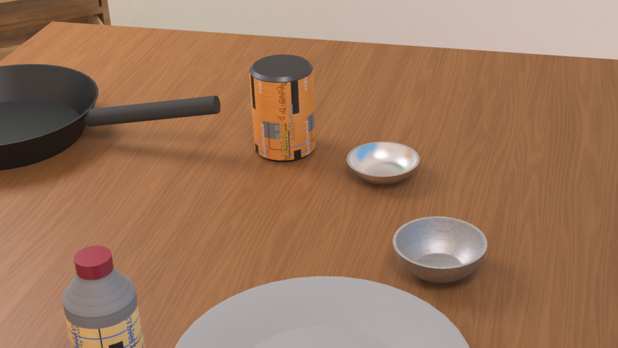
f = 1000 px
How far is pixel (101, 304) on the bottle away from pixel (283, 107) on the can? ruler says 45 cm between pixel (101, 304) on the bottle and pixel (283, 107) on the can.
45 cm
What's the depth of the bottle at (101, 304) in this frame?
86.8 cm
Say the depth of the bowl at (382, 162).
126.9 cm
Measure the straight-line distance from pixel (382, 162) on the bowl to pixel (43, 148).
43.9 cm
